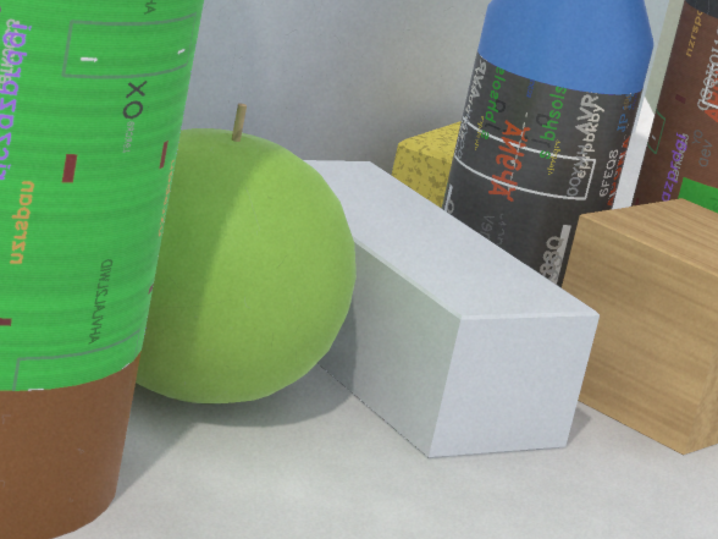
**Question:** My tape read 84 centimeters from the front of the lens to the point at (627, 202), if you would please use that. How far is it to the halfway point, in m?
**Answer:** That would be 0.42 meters.

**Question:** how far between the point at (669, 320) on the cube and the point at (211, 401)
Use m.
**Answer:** It comes to 0.142 meters.

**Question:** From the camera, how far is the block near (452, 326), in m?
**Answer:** That's 0.541 meters.

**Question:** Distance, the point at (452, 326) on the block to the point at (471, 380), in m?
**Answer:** Straight line: 0.018 meters.

